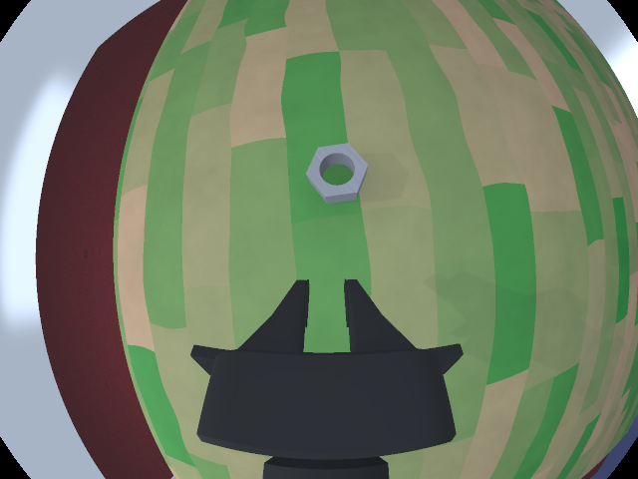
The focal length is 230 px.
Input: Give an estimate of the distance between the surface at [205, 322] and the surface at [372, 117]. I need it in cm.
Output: 23.2 cm
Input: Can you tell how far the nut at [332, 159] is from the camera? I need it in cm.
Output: 16.9 cm
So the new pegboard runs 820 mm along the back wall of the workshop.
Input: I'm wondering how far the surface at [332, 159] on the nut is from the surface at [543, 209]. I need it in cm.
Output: 21.2 cm
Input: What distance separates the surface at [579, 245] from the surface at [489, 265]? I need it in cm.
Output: 14.6 cm
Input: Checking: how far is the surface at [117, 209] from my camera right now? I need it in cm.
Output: 21.1 cm
